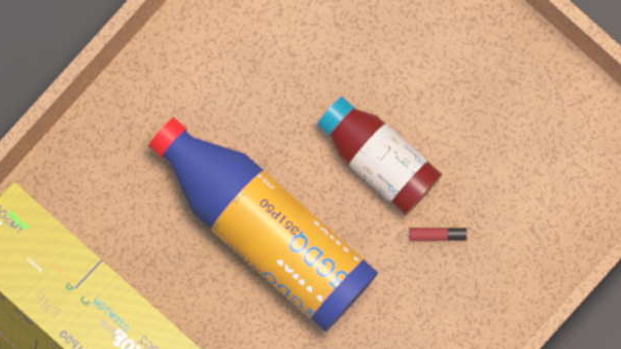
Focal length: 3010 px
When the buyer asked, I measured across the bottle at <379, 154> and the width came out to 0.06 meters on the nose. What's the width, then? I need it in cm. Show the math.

True span = 6.0 cm (given)
Answer: 6.0 cm
